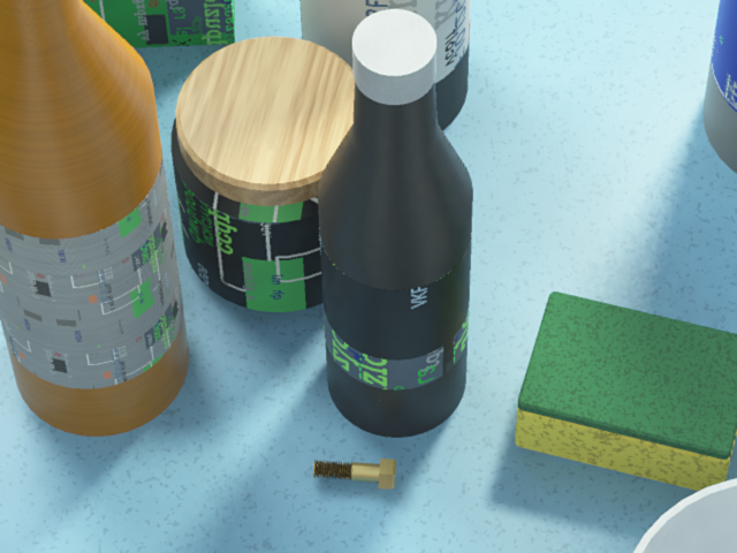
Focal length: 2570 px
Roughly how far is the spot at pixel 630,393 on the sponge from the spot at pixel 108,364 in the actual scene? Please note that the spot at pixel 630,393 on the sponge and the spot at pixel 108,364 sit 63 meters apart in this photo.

About 0.214 meters, going by the photo. Is 63 meters a typo?

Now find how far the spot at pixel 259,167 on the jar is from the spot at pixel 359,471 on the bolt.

It's about 0.134 meters.

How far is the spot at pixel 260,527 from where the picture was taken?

Around 1.068 meters.

